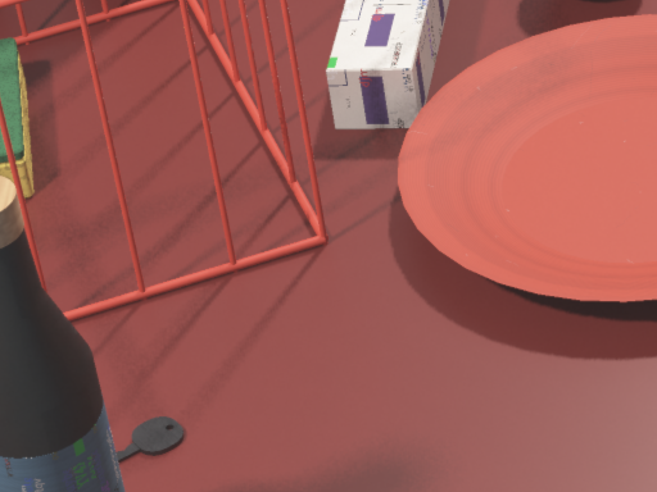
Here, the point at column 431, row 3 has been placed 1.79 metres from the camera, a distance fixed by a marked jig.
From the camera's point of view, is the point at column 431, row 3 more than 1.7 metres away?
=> yes
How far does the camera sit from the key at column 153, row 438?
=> 1.56 metres
